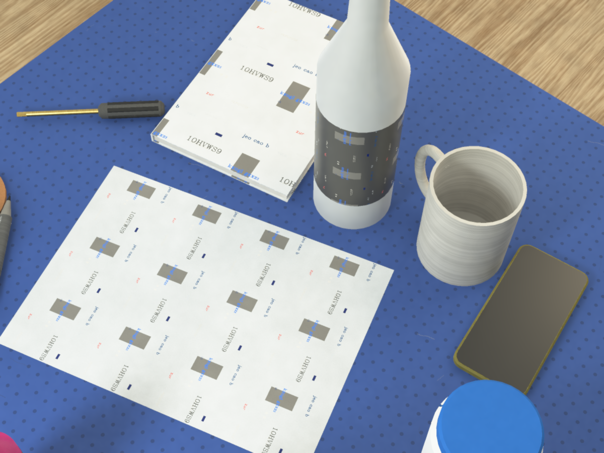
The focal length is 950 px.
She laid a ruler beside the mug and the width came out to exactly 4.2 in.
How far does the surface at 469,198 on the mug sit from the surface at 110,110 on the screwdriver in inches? 17.7 in
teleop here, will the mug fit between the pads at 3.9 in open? no
